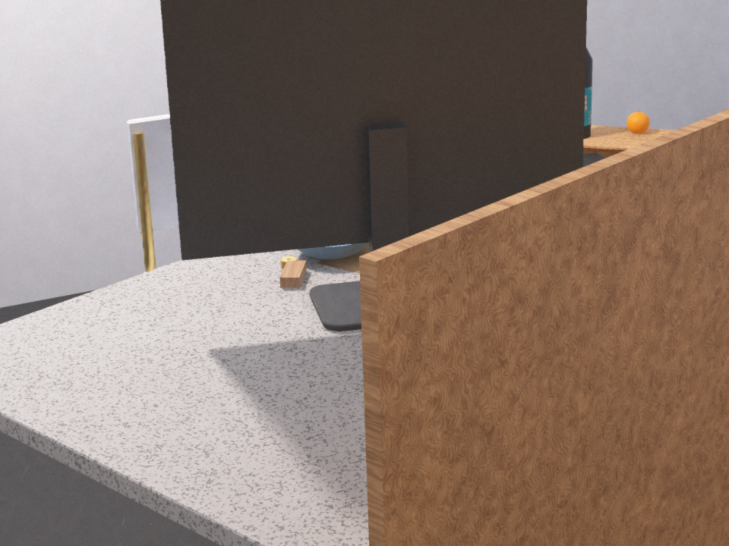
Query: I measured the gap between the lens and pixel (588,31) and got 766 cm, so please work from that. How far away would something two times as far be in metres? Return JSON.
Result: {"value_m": 15.32}
